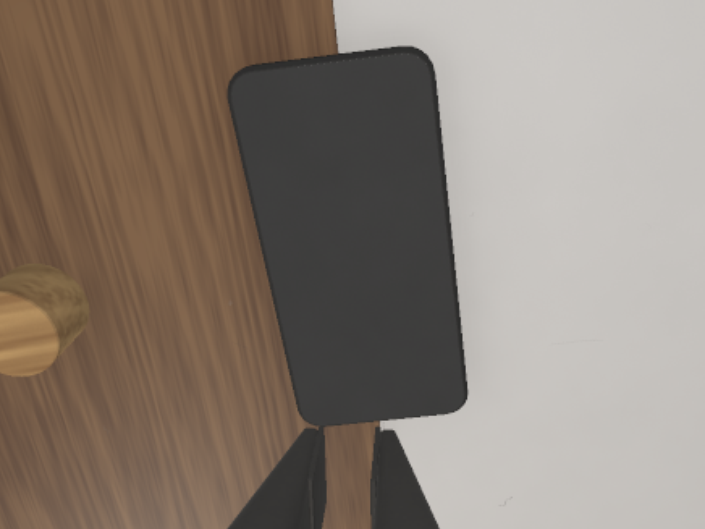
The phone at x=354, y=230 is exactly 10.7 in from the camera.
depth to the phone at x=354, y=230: 10.7 in.
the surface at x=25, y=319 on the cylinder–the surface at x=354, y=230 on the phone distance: 5.3 in.
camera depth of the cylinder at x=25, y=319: 10.9 in.
